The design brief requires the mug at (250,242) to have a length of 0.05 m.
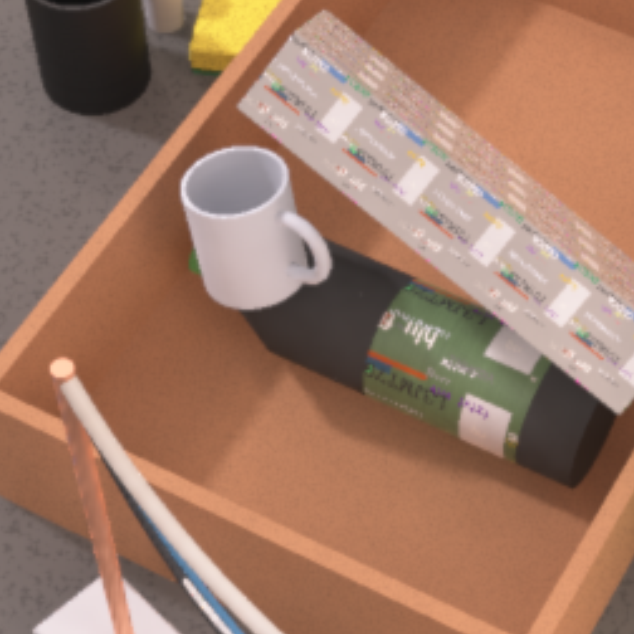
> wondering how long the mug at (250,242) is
about 0.11 m
